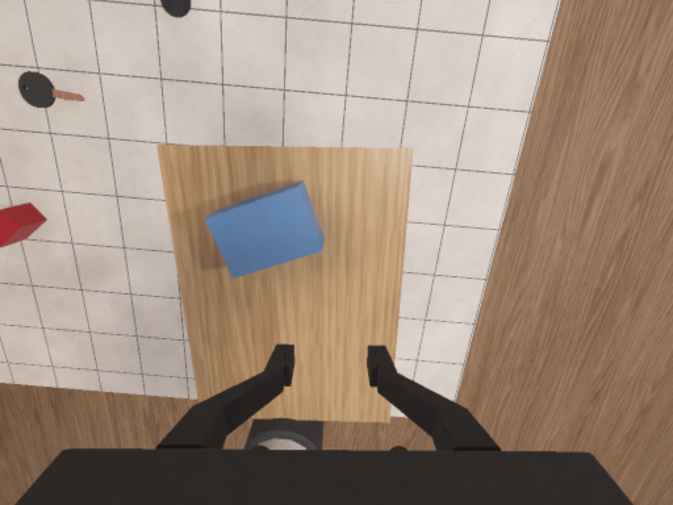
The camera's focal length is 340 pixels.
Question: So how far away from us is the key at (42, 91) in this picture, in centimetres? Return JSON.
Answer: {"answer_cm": 26.9}

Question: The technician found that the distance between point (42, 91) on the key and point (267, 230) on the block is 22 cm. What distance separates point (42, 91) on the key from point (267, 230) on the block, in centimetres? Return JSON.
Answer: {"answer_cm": 22}

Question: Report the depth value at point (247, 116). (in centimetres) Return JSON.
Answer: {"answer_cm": 28.6}

